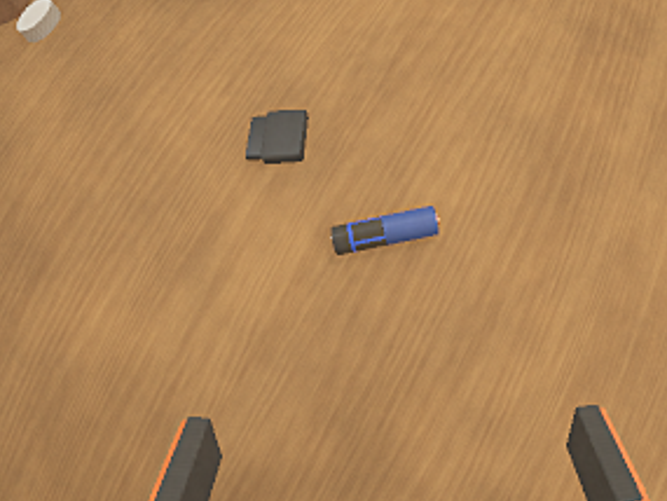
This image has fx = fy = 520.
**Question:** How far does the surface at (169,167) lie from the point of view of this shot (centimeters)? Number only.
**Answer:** 29.1

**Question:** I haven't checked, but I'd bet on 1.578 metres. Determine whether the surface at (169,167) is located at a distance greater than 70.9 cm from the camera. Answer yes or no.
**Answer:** no

